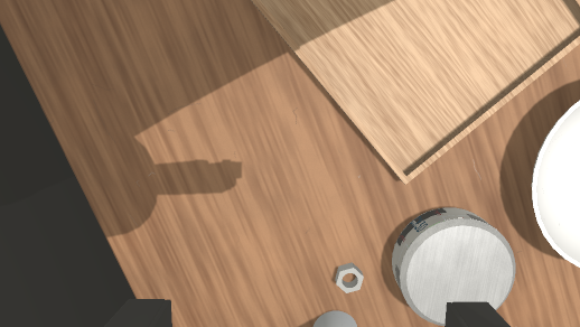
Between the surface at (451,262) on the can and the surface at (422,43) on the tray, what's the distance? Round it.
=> 16cm.
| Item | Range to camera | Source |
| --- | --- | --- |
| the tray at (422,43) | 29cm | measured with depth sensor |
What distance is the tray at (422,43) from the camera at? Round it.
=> 29cm.
